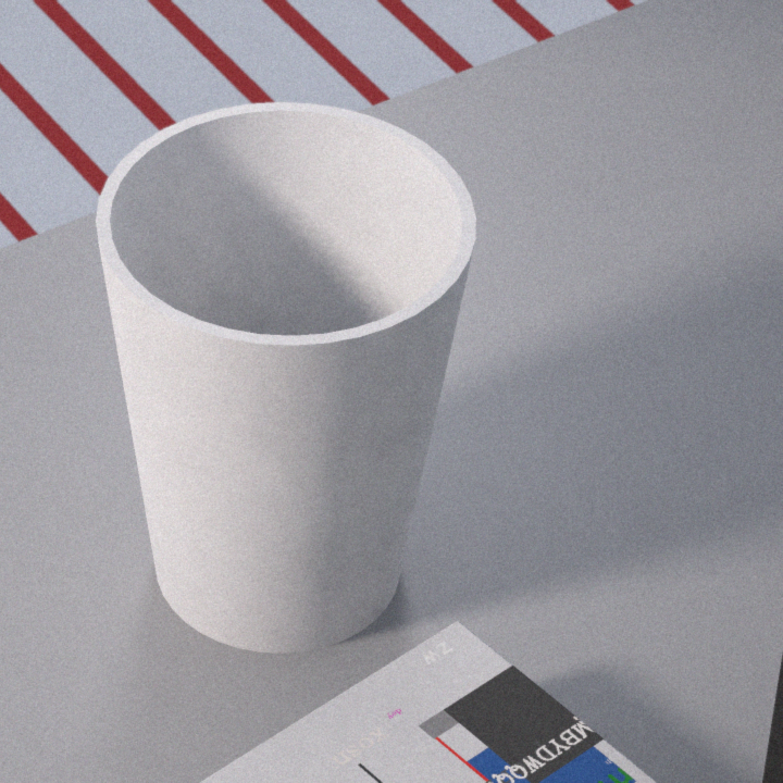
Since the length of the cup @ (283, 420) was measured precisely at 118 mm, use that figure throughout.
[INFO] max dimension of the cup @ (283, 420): 118 mm
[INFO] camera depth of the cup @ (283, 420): 746 mm
